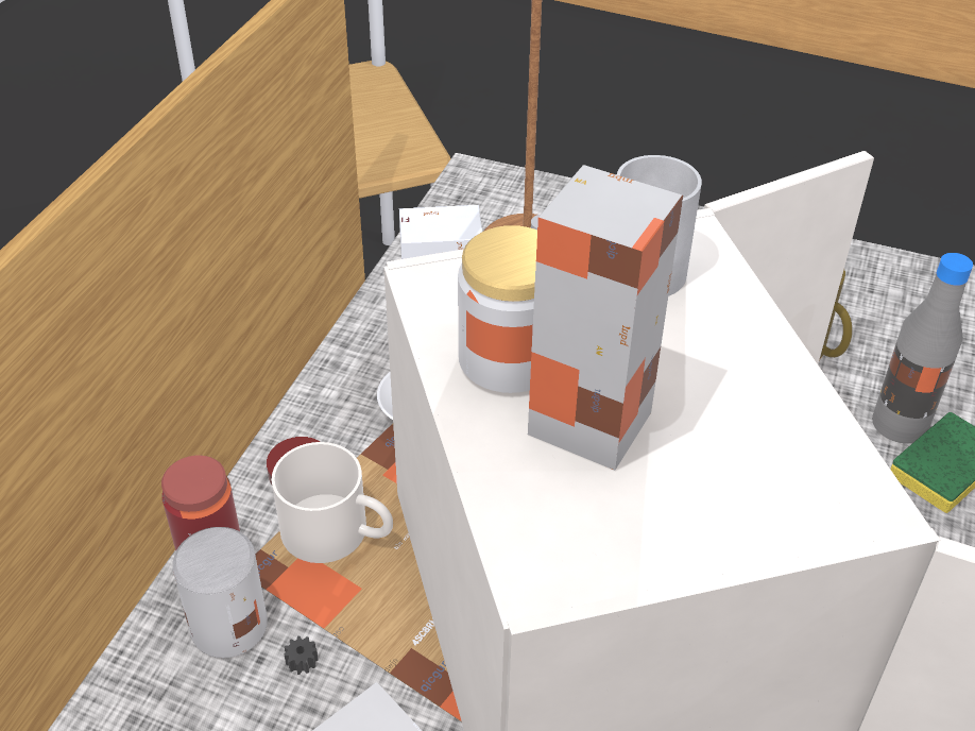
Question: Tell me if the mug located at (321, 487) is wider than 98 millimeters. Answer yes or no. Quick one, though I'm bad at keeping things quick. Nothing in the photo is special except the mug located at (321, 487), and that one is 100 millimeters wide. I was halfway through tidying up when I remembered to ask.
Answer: yes

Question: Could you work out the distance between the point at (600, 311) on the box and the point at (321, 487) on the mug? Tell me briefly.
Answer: It comes to 563 millimeters.

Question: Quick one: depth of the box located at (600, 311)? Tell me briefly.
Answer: The camera is 809 millimeters from the box located at (600, 311).

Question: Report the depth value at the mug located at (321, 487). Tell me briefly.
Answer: 1288 millimeters.

